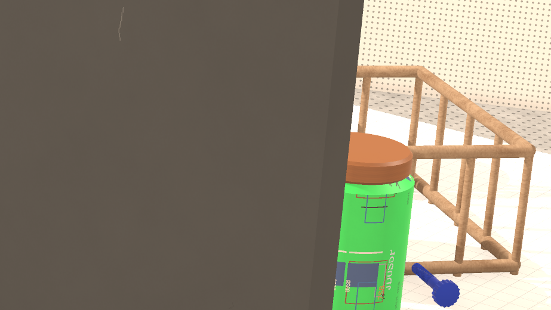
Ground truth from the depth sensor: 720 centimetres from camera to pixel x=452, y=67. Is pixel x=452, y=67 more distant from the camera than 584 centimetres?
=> yes
